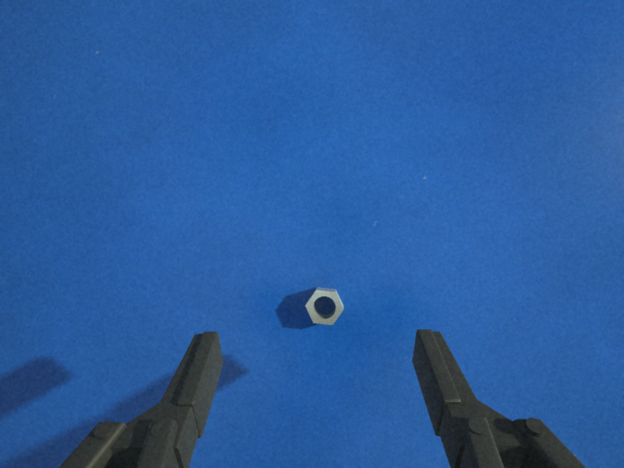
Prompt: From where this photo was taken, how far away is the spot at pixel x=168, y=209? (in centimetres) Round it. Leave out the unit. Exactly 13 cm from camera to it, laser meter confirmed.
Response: 13

